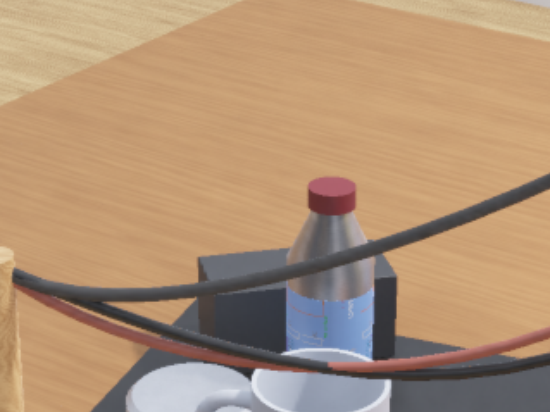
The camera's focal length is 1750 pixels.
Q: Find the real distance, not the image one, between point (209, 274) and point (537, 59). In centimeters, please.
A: 69.2 centimetres.
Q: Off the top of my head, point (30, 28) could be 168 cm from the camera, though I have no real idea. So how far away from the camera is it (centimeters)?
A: 379.7 centimetres.
